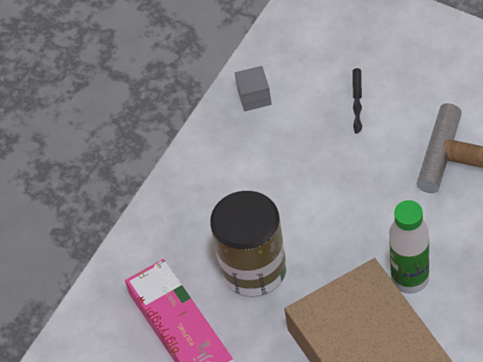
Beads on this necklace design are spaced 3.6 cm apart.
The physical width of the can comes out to 7 cm.
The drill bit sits 198 cm from the camera.
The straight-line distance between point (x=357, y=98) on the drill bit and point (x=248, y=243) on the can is 30 cm.
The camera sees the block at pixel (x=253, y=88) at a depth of 196 cm.
